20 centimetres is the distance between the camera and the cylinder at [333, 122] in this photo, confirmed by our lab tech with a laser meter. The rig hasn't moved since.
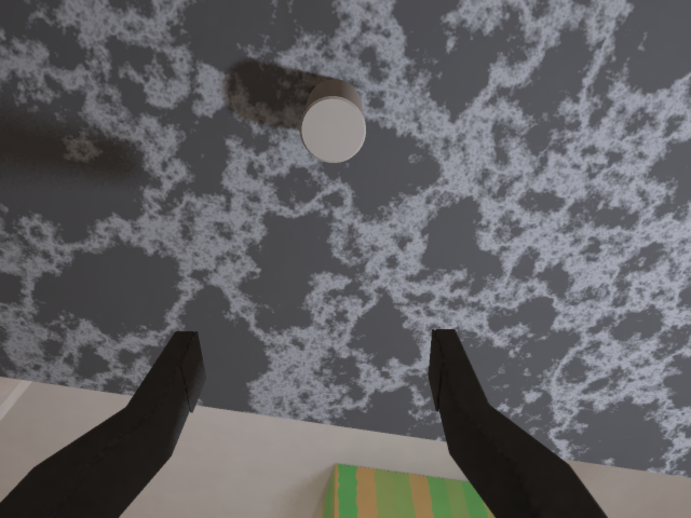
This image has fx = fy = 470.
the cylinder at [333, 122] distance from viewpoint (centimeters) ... 20
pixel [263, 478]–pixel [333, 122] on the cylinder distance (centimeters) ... 182.5
